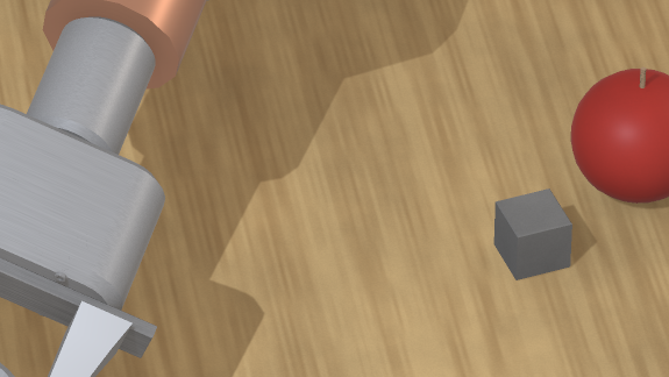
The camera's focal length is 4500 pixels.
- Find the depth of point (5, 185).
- It's about 1.77 m away.
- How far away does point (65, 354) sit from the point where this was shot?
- Roughly 1.76 m from the viewpoint.
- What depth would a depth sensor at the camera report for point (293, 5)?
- Depth: 2.14 m.
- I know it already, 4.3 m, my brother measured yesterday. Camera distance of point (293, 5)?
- Depth: 4.3 m.
